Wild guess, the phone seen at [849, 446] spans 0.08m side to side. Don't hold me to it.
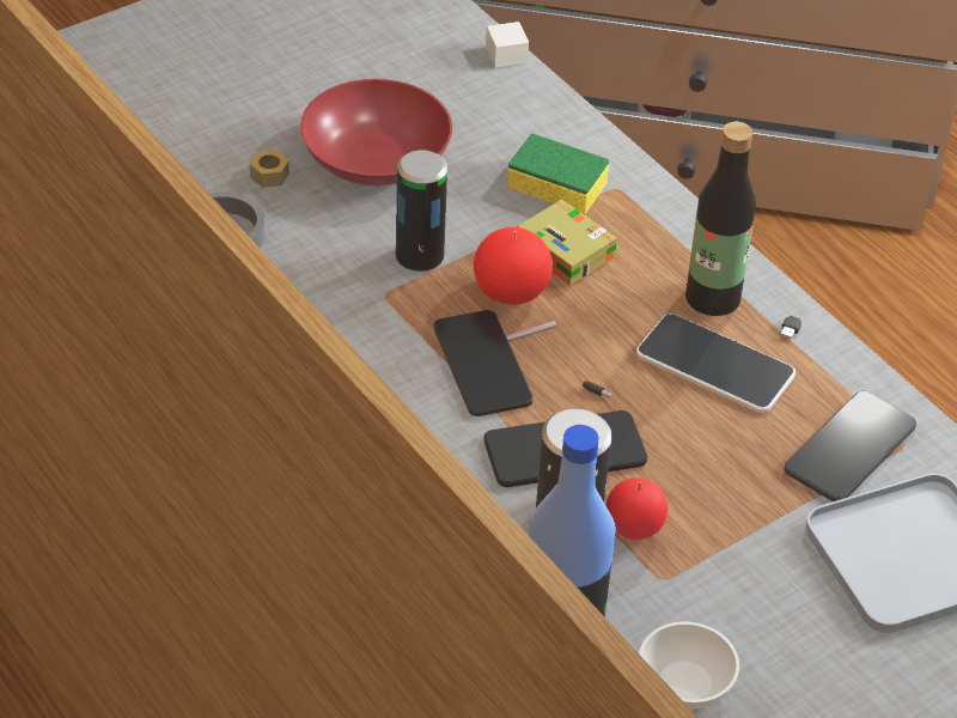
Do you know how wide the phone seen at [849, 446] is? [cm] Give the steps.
Depth ≈ 238.2 cm
Endpoints: (826, 422), (874, 470)
Span in the image = √((874 - 826)² + (470 - 422)²) = 68 px
Focal length ≈ 2350 px
Physical span = depth · span in the image / focal length = 238.2 · 68 / 2350 = 6.9 cm
